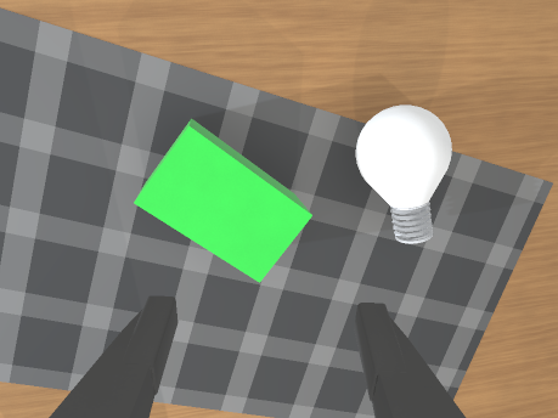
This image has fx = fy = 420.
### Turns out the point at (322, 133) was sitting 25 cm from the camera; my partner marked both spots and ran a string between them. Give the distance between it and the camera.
25 cm.

